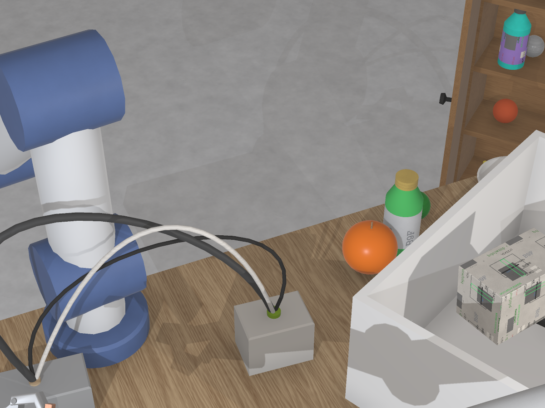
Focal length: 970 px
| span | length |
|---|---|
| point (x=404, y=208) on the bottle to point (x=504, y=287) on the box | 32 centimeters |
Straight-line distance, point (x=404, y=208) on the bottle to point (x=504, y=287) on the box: 32 centimeters.
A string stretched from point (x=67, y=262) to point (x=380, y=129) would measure 250 centimeters.
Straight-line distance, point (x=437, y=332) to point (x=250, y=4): 321 centimeters.
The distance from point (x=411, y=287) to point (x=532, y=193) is 36 centimeters.
